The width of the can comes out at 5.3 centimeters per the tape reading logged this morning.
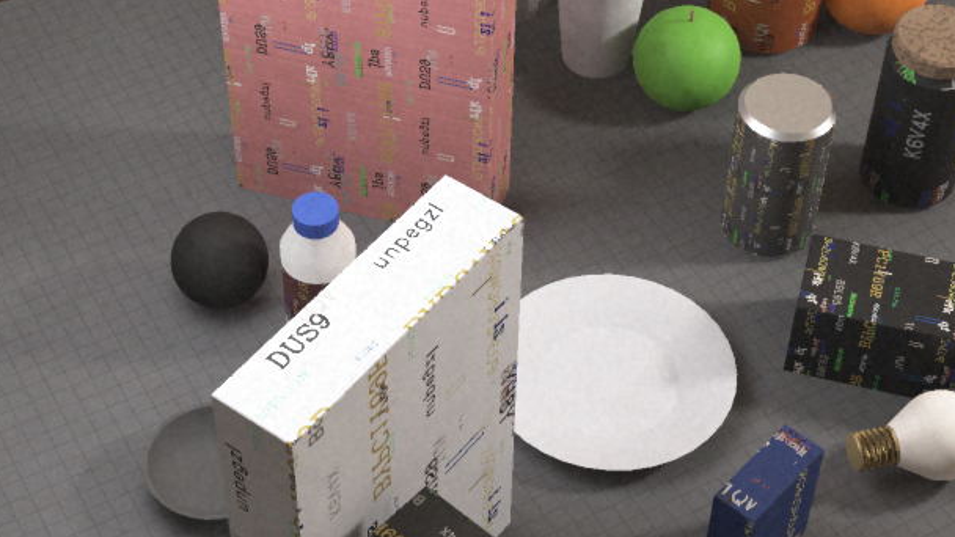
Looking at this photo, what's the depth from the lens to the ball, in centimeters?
That's 109.1 centimeters.
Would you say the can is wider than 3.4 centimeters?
Yep.
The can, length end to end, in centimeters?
10.6 centimeters end to end.
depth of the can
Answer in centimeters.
109.4 centimeters.
